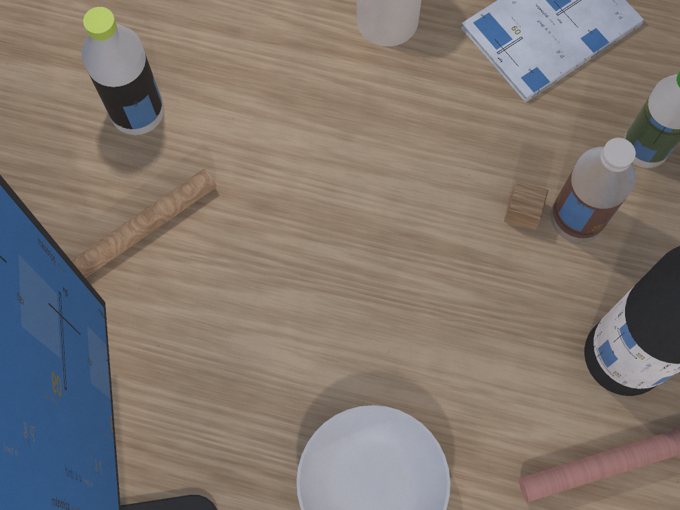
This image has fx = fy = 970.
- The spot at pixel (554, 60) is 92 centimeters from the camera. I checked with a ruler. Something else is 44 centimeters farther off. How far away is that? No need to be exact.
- 136 centimeters.
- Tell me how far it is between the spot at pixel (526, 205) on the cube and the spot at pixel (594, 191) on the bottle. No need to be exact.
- ~9 centimeters.
